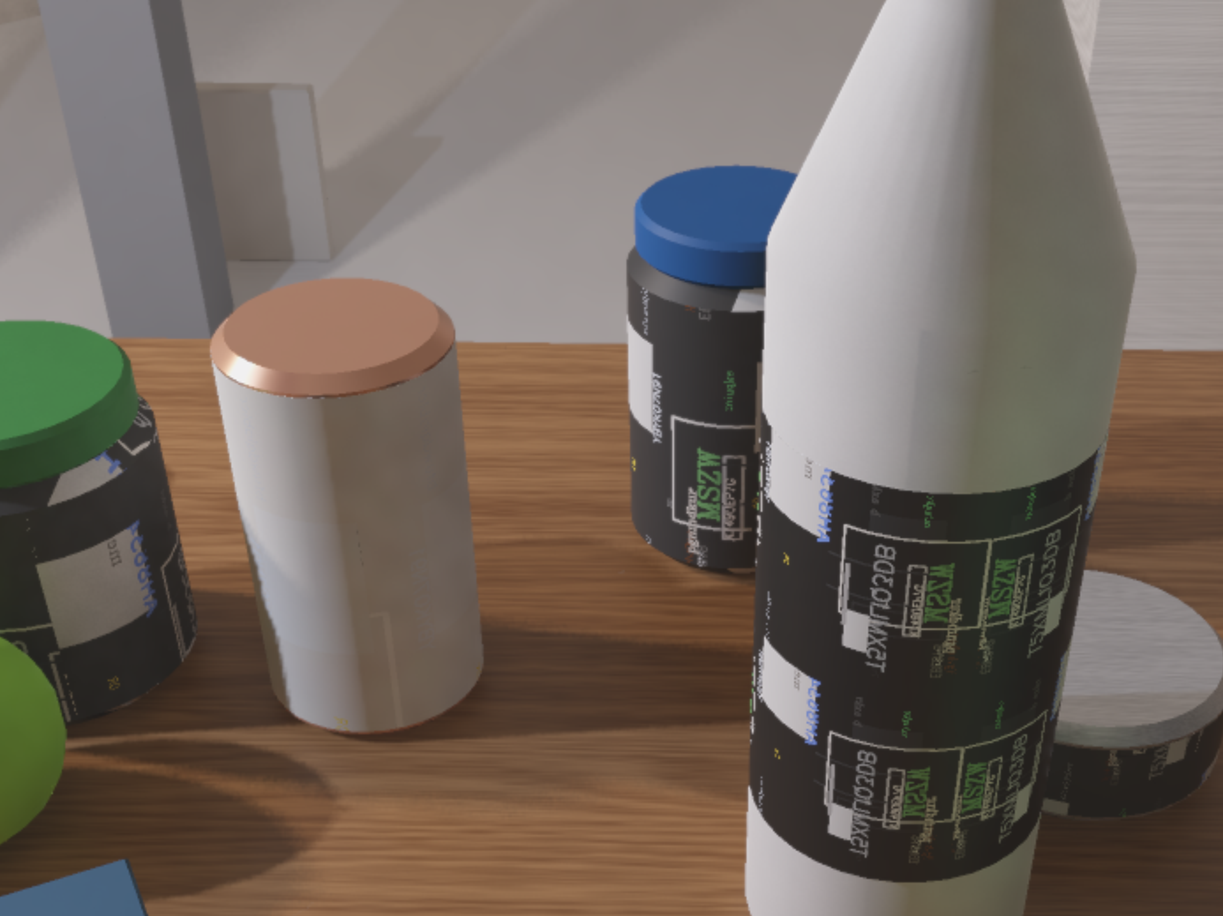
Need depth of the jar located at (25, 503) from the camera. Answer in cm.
47 cm
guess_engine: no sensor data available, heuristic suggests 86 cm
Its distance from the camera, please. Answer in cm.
47 cm
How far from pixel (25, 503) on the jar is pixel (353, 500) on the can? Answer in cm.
9 cm
